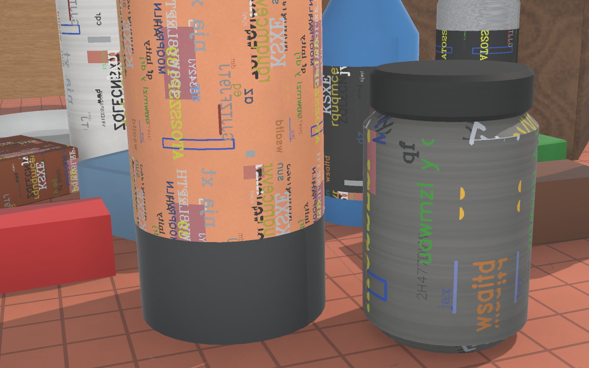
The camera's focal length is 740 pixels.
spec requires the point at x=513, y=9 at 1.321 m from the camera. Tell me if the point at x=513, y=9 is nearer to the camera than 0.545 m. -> Yes
